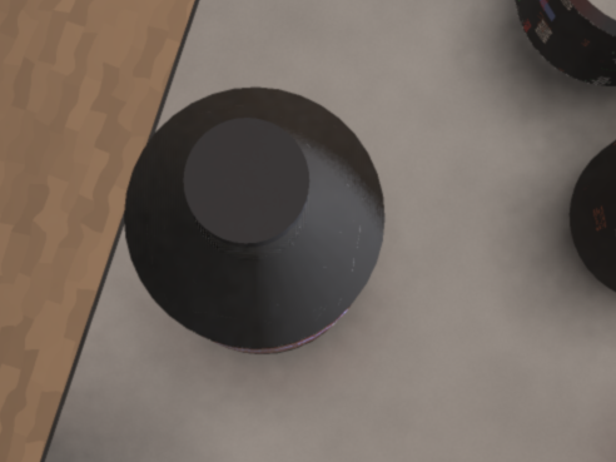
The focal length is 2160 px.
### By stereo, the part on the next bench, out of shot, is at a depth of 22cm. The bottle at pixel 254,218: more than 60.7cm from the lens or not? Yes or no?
No.

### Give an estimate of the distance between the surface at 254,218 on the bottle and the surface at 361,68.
Around 31.3cm.

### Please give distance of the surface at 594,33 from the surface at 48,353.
Around 91.4cm.

